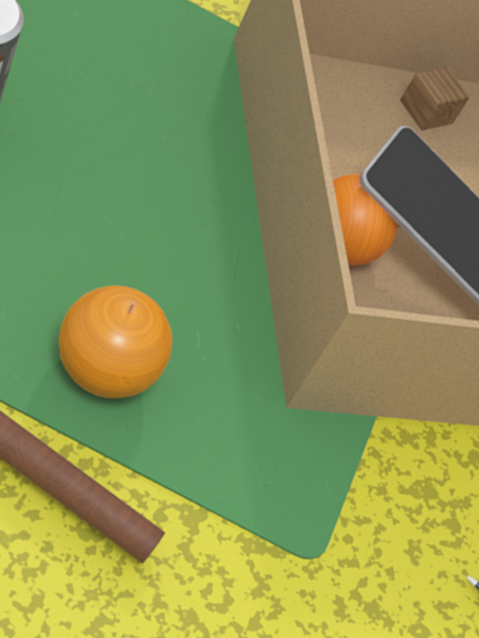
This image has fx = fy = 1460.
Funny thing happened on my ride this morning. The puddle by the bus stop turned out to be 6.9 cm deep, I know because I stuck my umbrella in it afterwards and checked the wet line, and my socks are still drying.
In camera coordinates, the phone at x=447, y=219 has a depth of 112.2 cm.
